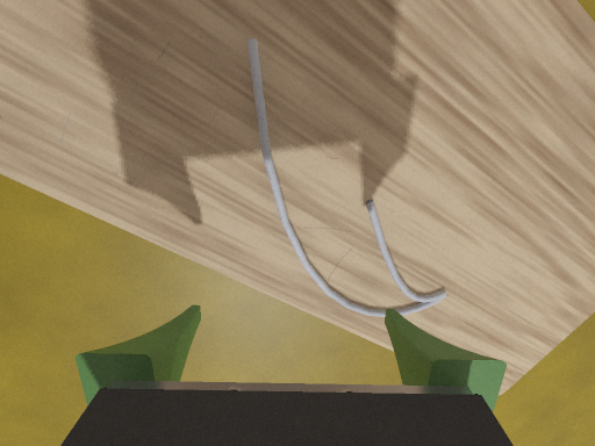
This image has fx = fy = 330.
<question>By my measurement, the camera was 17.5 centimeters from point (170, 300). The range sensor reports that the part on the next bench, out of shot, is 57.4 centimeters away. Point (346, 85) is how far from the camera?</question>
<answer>The camera is 14.1 centimeters from point (346, 85).</answer>
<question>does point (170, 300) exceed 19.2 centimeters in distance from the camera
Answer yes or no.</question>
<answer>no</answer>
